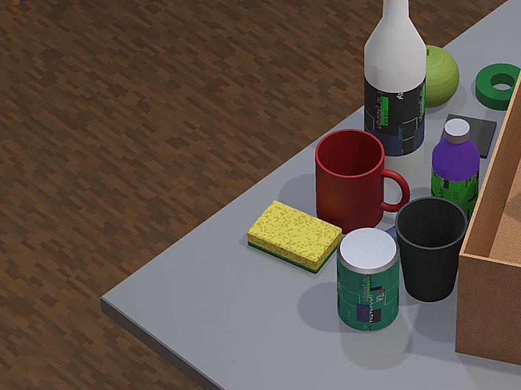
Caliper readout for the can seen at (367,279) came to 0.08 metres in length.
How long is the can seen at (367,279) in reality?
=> Based on your figure, 0.08 metres.
